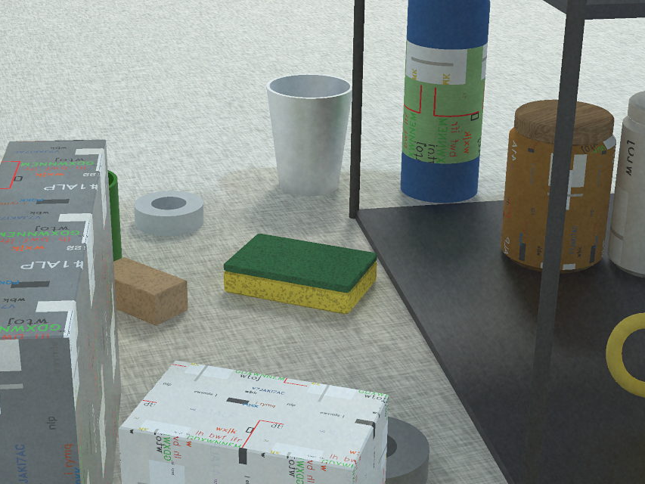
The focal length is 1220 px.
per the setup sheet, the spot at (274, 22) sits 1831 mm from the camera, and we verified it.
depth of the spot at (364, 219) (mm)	1109
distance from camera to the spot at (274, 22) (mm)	1831
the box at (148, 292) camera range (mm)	923
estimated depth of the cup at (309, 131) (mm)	1146
